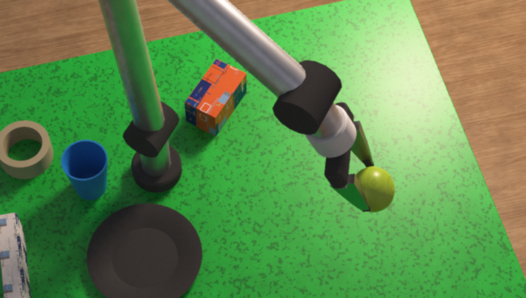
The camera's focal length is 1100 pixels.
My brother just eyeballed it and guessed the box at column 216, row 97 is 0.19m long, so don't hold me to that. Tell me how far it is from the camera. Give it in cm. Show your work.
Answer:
Real span: about 13.8 cm
Endpoints: (195, 125), (235, 68)
Span in pixels = sqrt((235 - 195)^2 + (125 - 68)^2) = 70 px
Depth = focal length * real span / span in pixels = 1100 * 13.8 / 70 = 216.9 cm
